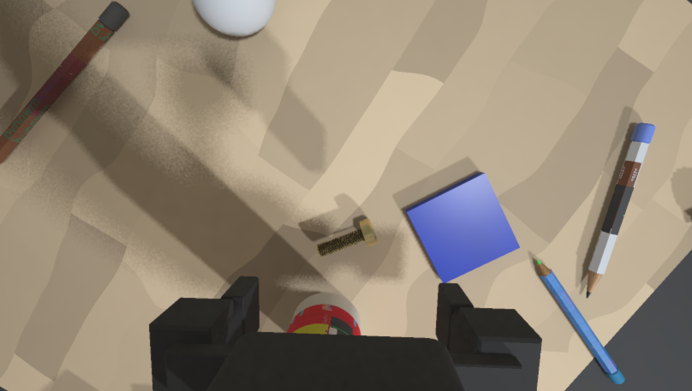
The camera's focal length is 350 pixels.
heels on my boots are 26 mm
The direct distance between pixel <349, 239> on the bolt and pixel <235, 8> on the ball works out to 126 mm.
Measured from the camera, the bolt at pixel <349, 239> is 197 mm away.
